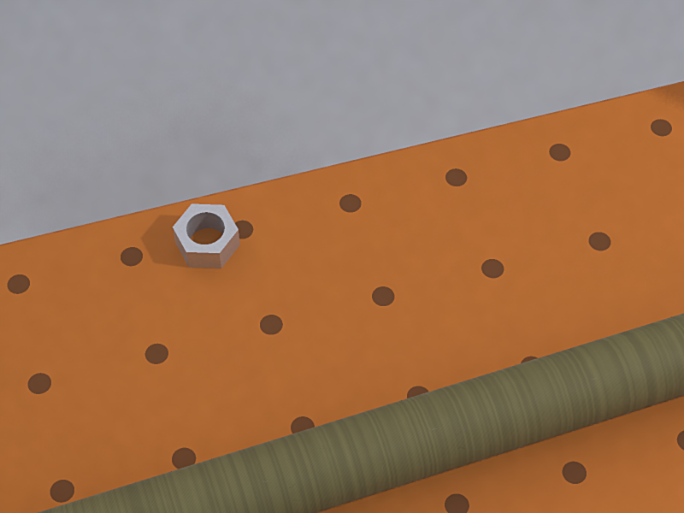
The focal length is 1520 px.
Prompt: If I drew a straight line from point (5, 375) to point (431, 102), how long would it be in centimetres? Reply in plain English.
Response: About 120.8cm.

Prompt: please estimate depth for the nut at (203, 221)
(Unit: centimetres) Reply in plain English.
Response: 52.1cm.

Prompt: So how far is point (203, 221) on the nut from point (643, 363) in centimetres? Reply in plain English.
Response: Around 15.6cm, point to point.

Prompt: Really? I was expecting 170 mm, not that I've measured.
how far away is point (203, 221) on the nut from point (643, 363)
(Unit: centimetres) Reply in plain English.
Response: About 15.6cm apart.

